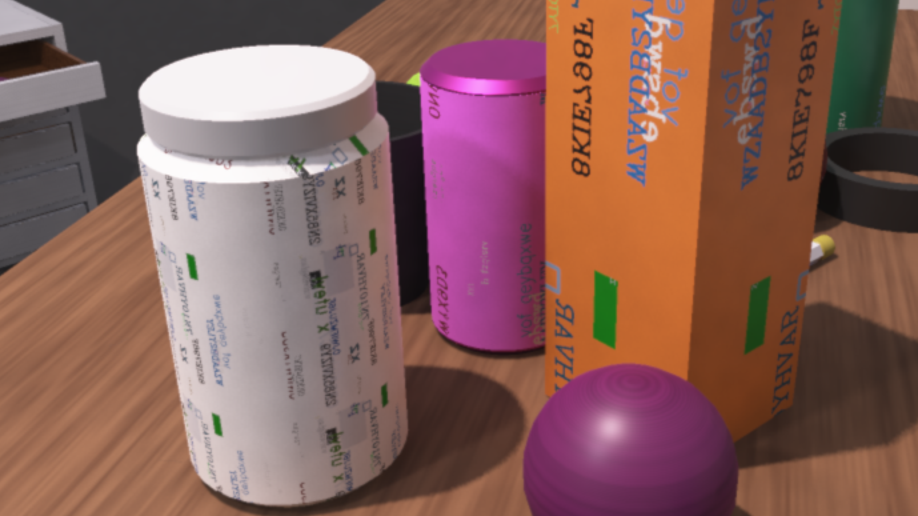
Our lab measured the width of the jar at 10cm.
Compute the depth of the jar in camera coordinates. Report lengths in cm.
43.1cm
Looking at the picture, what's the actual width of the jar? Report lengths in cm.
10cm
